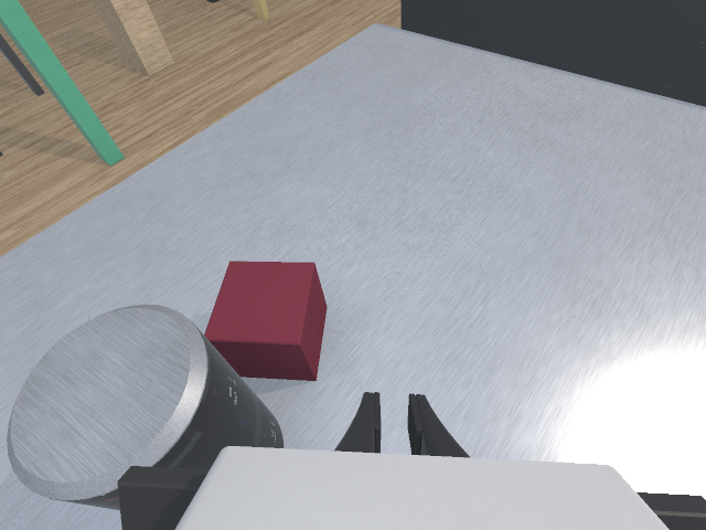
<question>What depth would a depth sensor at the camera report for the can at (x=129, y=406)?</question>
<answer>Around 123 mm</answer>
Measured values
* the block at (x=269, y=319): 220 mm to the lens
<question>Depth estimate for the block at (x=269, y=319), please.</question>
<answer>220 mm</answer>
